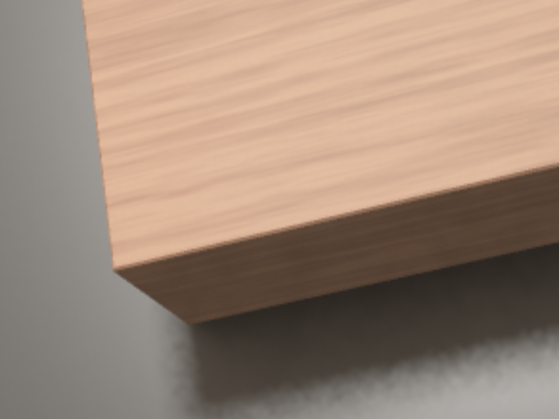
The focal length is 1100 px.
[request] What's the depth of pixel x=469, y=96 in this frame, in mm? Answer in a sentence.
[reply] The range from the camera to pixel x=469, y=96 is 146 mm.
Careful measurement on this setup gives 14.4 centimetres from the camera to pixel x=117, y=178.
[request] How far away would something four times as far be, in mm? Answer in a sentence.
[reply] That comes to 576 mm.
